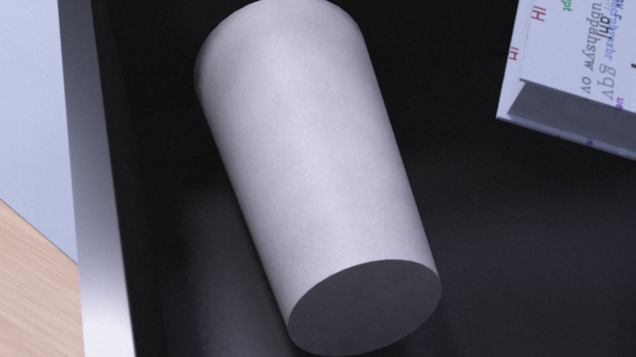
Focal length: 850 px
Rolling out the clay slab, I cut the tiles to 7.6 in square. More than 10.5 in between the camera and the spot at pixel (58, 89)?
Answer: Yes.
